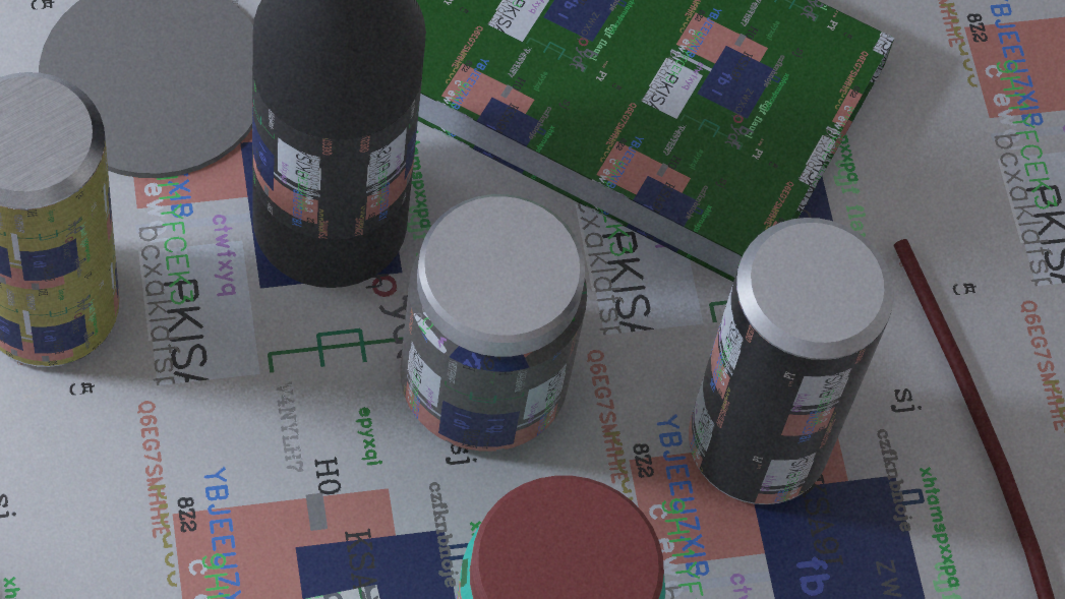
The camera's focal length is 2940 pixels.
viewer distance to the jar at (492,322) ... 1013 mm
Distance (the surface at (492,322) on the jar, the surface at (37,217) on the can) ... 160 mm
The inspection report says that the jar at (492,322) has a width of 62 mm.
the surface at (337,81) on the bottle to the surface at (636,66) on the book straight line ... 194 mm
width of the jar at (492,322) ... 62 mm
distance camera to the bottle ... 1002 mm
